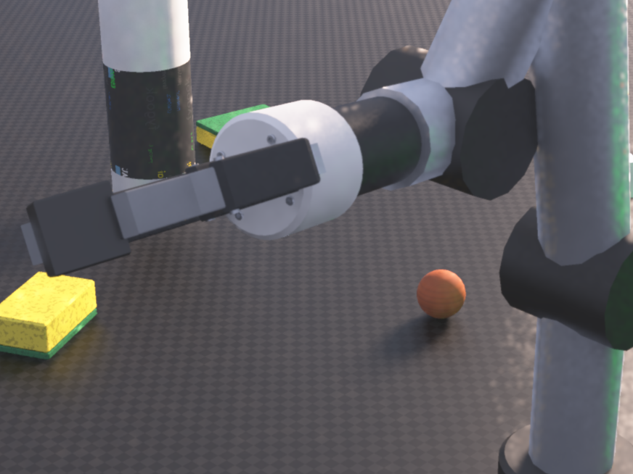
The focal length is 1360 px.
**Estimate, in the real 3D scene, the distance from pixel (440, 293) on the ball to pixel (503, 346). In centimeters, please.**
7 centimeters

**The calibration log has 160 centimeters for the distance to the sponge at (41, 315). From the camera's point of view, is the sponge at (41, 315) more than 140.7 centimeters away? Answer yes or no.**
yes

